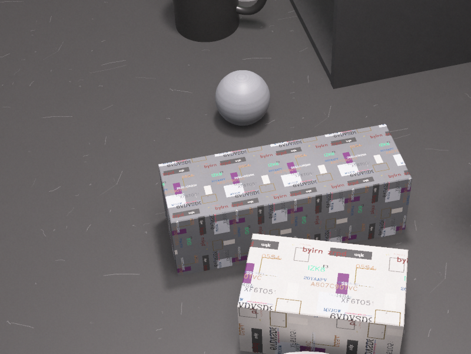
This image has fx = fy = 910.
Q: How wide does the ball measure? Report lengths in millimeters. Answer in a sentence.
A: For the ball, the width is 56 mm.
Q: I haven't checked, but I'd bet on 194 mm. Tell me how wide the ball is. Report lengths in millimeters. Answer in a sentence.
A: Measured across, the ball comes to 56 mm.
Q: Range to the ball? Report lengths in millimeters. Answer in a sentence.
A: Seen from the camera, the ball lies at a depth of 912 mm.
